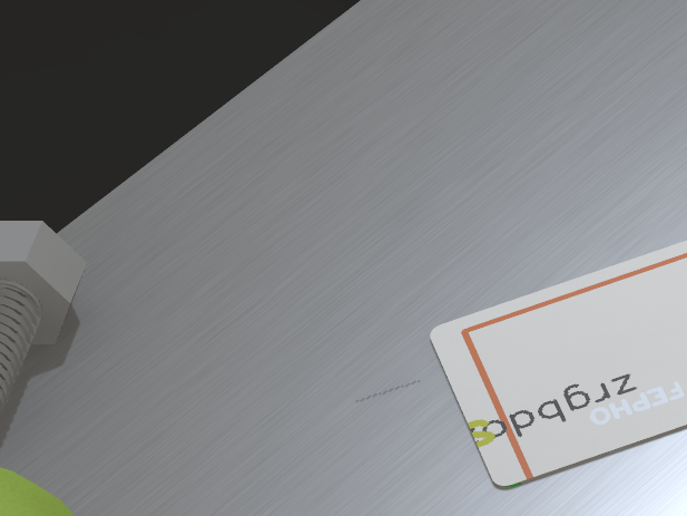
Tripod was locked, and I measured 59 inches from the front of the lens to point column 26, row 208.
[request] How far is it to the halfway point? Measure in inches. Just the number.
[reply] 29.5
